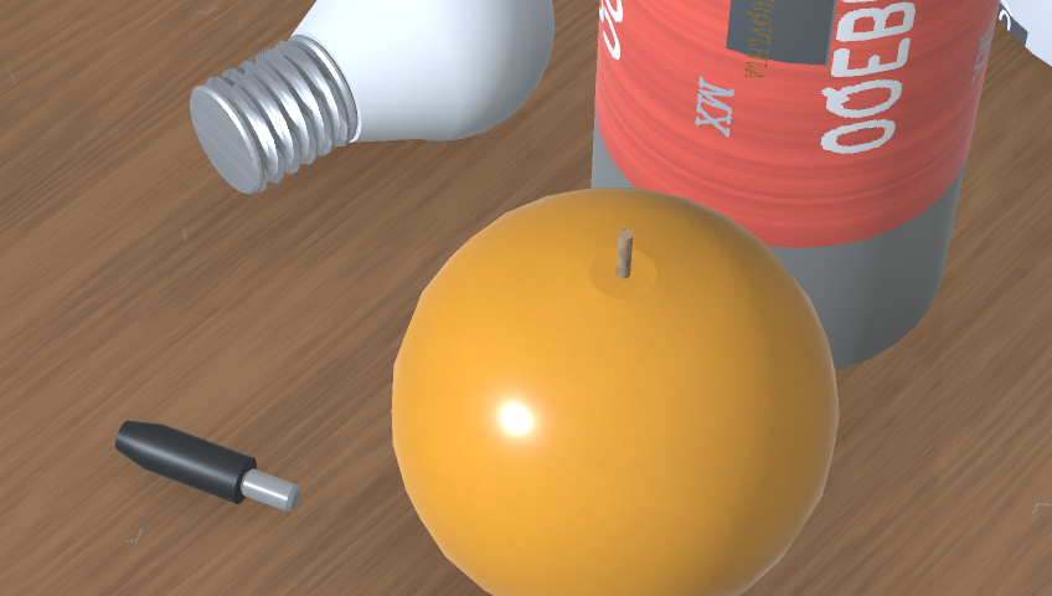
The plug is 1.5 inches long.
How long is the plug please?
1.5 inches.
